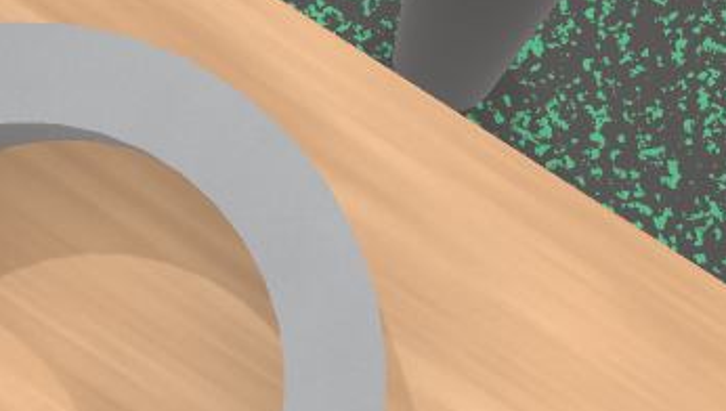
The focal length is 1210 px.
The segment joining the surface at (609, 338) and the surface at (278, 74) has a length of 70 mm.
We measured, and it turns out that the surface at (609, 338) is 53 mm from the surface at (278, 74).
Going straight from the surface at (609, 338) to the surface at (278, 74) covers 53 mm.
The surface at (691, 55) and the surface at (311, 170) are 681 mm apart.
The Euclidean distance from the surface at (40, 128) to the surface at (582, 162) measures 655 mm.
